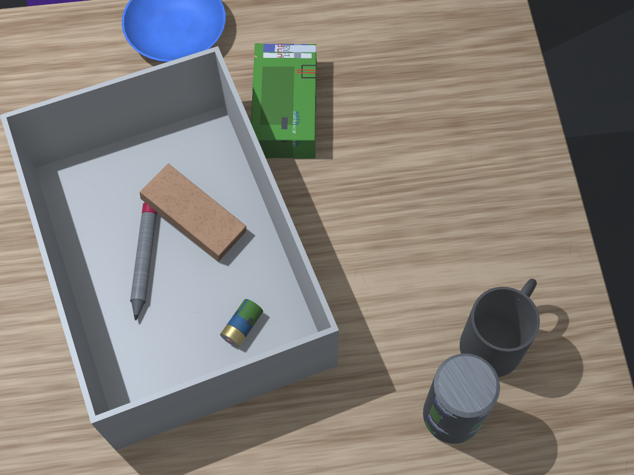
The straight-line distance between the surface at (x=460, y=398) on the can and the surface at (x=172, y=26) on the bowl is 65cm.
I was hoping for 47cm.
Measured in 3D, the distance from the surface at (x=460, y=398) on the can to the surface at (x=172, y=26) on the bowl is 65cm.
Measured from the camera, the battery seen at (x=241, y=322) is 106cm away.
